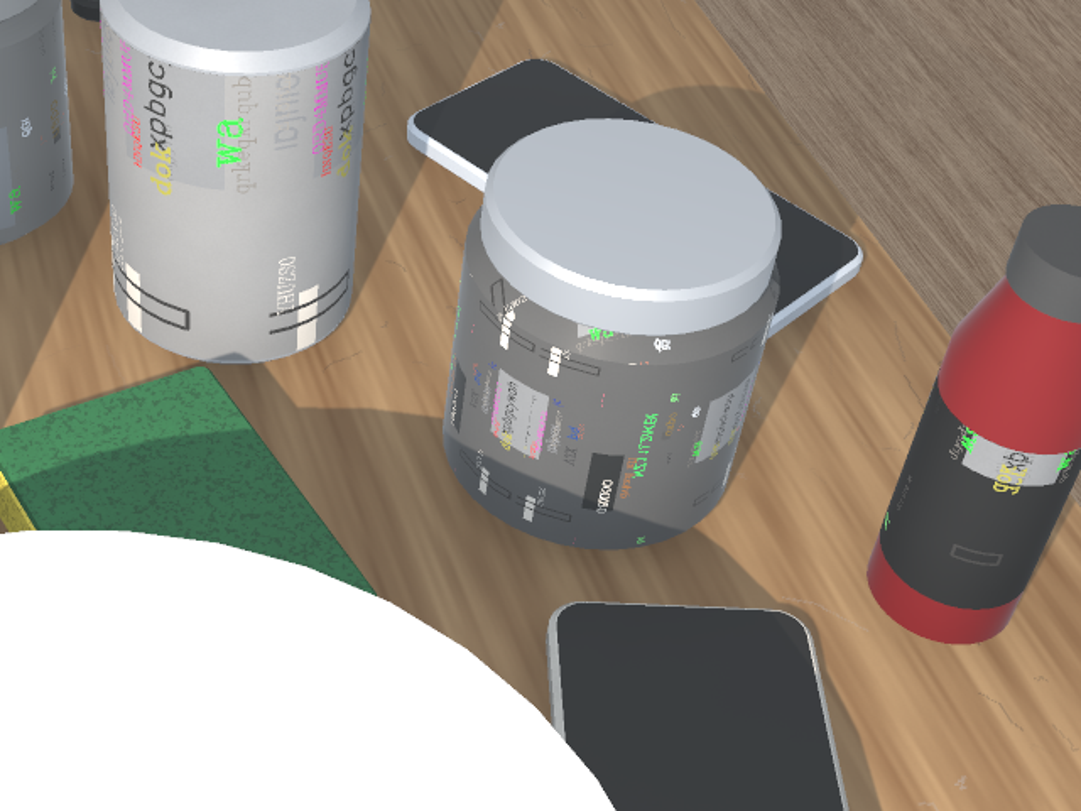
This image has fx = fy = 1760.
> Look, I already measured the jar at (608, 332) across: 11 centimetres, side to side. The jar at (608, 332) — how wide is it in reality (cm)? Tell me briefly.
11 centimetres
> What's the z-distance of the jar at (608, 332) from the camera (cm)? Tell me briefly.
That's 59.6 centimetres.
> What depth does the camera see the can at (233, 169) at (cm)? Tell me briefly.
It's 64.8 centimetres away.
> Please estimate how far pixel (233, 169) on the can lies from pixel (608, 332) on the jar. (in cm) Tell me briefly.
15.8 centimetres
